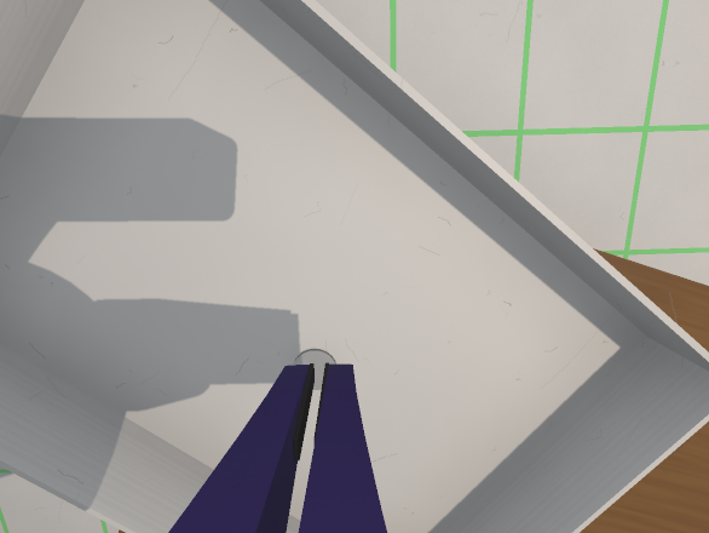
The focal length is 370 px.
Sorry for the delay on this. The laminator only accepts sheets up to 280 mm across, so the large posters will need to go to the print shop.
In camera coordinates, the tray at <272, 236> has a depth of 144 mm.
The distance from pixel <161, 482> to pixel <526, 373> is 158 mm.
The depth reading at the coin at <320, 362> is 156 mm.
